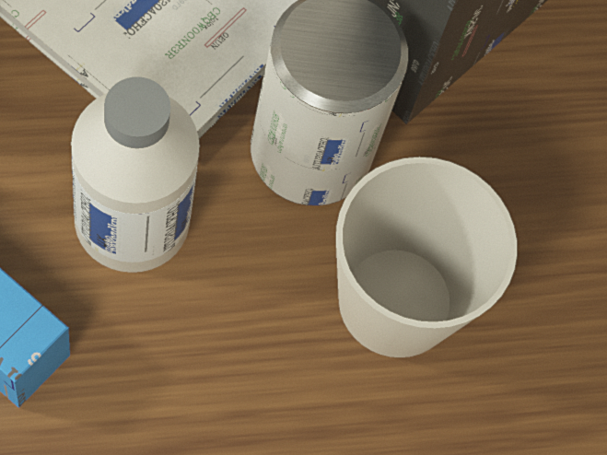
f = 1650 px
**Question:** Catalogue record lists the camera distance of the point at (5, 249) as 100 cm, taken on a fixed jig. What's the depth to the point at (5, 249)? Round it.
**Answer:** 100 cm

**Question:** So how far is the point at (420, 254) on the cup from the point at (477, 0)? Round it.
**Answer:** about 17 cm

